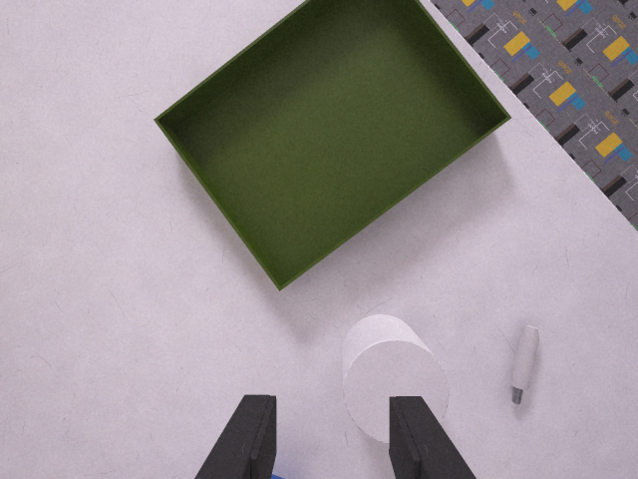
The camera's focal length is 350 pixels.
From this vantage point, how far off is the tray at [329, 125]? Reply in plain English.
Depth: 24.2 centimeters.
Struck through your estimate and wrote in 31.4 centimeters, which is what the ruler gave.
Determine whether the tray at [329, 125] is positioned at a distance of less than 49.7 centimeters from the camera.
yep
